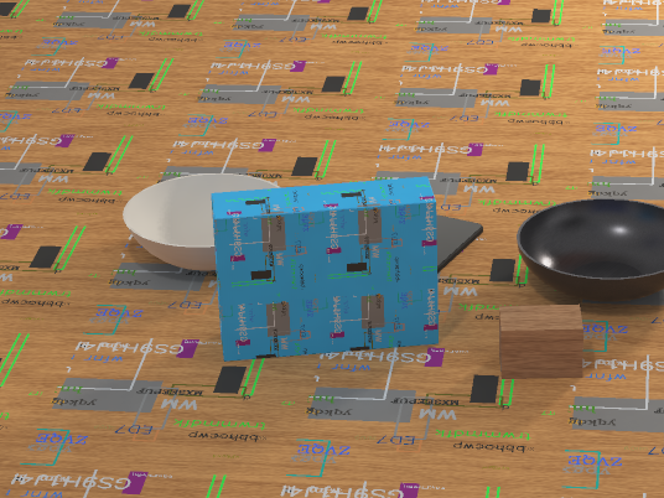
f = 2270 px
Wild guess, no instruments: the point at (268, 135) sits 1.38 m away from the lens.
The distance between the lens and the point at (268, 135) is 2.8 m.
